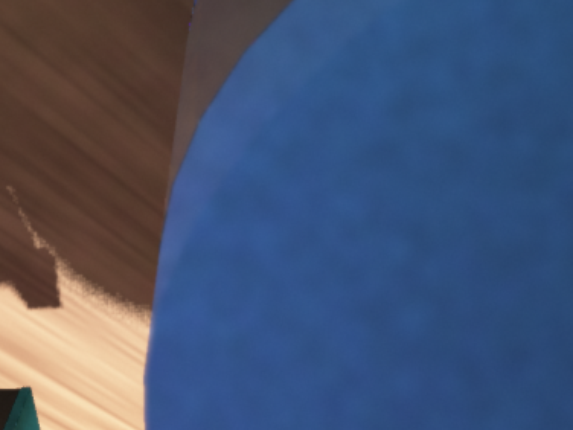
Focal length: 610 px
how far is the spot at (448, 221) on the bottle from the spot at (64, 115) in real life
Approximately 11.3 cm
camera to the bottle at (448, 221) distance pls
Approximately 2.2 cm
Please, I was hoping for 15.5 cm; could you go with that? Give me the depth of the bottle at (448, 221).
Approximately 2.2 cm
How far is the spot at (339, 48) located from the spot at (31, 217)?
Approximately 12 cm
